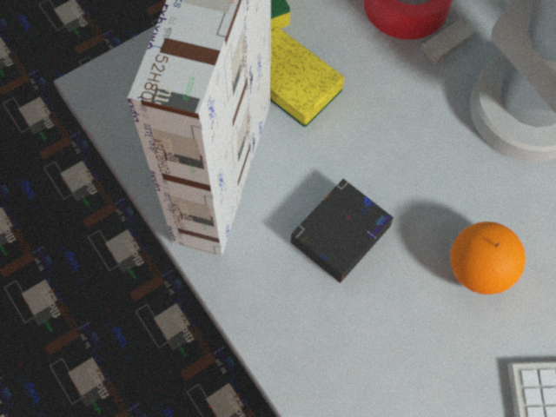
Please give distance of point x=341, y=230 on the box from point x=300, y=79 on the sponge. about 198 mm
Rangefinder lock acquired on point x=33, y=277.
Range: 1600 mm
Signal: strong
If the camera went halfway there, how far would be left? 800 mm
